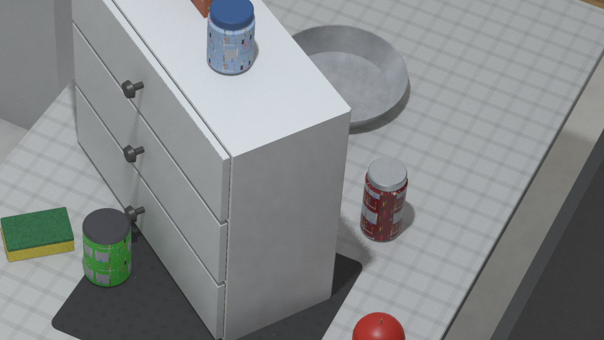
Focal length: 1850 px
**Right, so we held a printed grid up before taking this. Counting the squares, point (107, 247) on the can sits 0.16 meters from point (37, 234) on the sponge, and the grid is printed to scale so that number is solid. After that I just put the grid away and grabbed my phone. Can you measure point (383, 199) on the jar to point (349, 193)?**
0.16 meters

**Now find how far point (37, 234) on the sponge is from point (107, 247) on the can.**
0.16 meters

